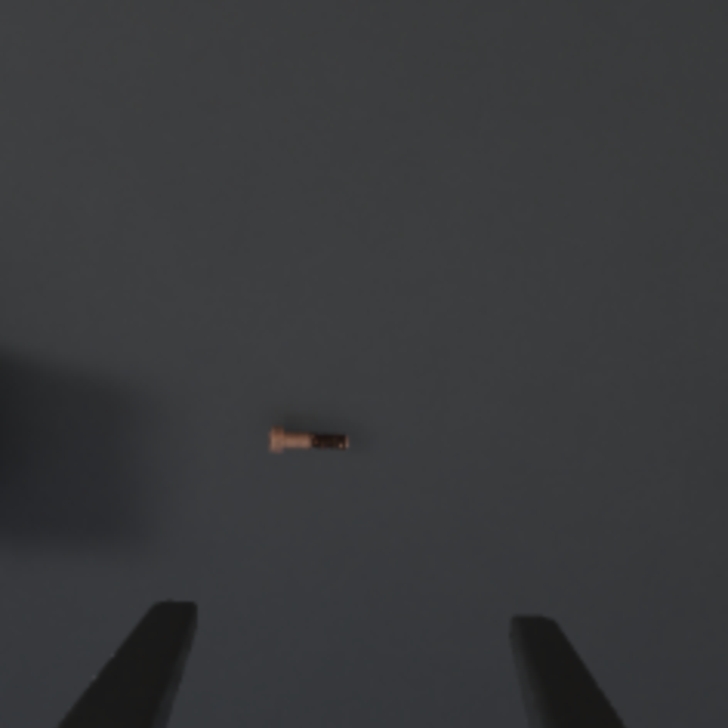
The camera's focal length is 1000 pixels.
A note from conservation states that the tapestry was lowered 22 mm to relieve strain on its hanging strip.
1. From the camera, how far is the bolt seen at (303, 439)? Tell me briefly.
Roughly 233 mm from the viewpoint.
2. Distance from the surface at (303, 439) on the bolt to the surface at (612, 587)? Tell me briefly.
About 100 mm.
